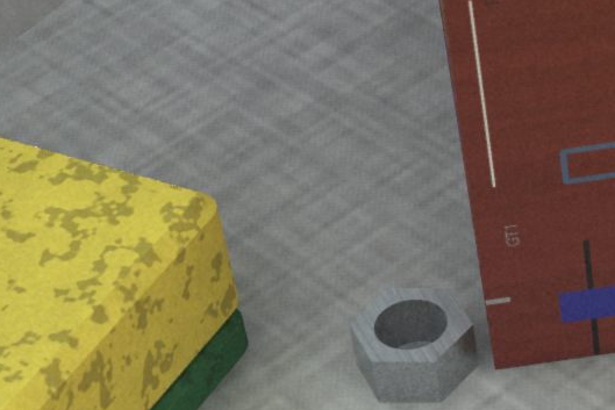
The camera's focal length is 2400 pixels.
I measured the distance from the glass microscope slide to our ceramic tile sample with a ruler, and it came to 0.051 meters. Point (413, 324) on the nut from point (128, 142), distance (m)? 0.06 meters.
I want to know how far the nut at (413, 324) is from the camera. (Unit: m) 0.287 meters.
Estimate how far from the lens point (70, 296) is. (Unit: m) 0.266 meters.
